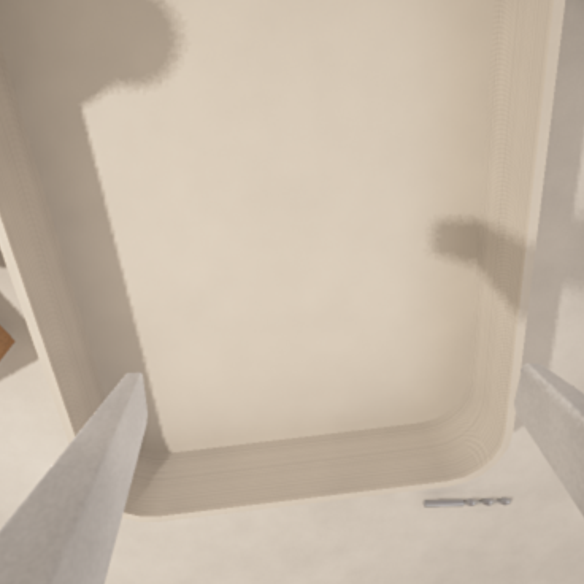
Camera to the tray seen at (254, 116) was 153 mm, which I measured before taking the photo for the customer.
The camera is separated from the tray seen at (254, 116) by 153 mm.
